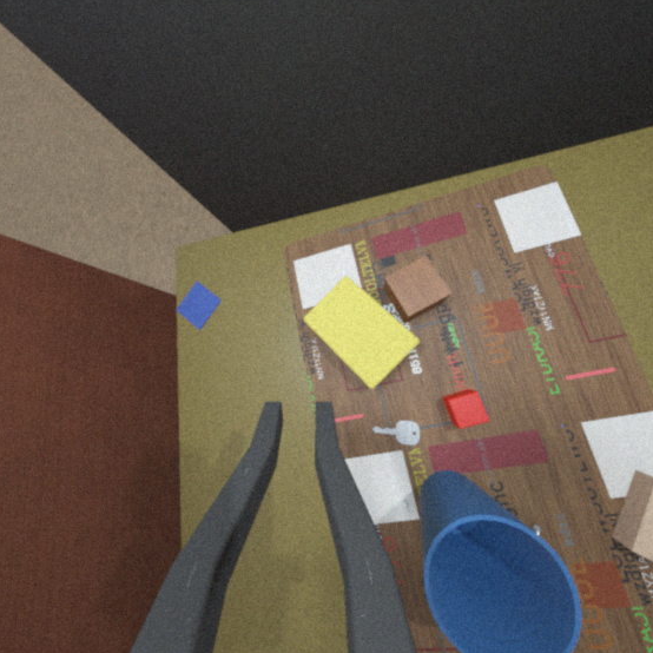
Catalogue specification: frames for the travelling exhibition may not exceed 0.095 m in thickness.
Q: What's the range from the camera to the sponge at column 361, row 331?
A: 0.283 m
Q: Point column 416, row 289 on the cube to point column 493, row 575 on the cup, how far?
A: 0.255 m
